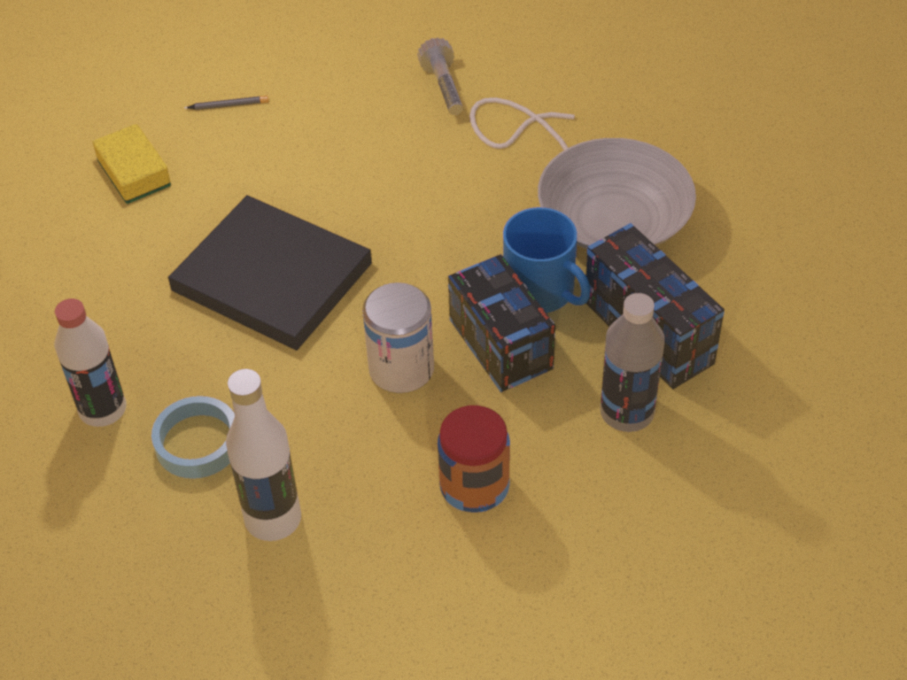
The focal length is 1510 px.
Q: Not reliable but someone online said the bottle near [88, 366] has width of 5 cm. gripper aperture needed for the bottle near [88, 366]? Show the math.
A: Distance ≈ 159.9 cm
Edges: (63, 370), (111, 354)
Apparent size = √((111 − 63)² + (370 − 354)²) = 51 px
Physical size = distance × apparent size ÷ focal length = 159.9 × 51 ÷ 1510 = 5.4 cm
